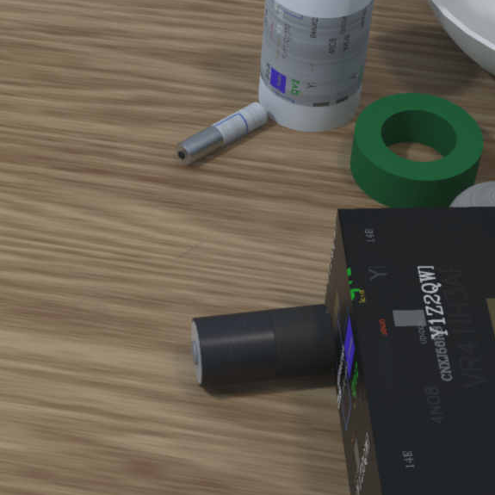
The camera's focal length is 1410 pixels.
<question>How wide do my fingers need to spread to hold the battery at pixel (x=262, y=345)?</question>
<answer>About 2.5 cm.</answer>
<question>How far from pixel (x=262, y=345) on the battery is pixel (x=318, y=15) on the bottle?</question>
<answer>That's roughly 14.8 cm.</answer>
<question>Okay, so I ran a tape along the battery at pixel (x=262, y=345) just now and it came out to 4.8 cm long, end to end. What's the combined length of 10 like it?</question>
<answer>That comes to 48 cm.</answer>
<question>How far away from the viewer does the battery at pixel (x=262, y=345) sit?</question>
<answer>47.2 cm from the camera.</answer>
